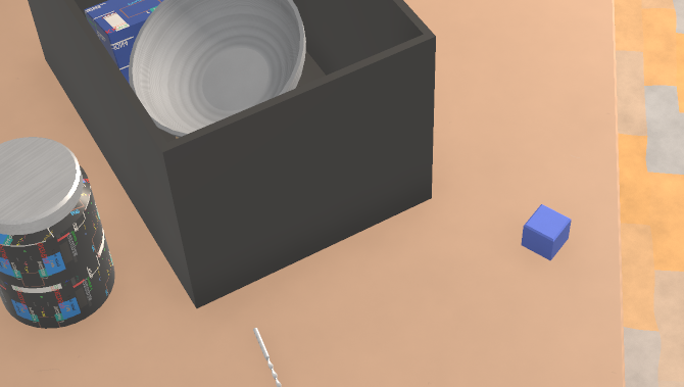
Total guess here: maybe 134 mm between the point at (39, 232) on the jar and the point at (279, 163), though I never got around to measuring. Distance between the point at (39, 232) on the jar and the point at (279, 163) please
about 163 mm
